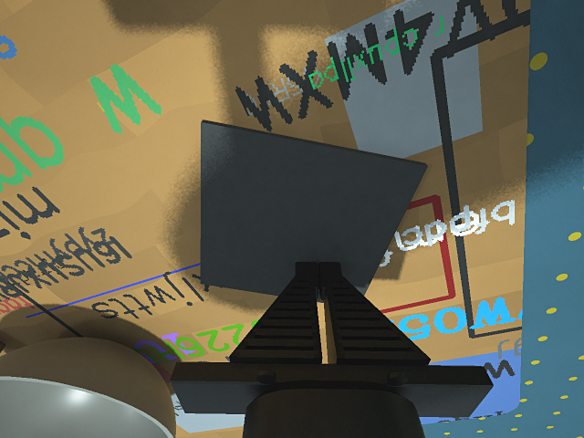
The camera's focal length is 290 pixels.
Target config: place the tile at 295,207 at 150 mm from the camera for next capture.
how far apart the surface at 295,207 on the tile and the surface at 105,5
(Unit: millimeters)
Approx. 81 mm
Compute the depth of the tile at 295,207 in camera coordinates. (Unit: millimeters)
Approx. 110 mm
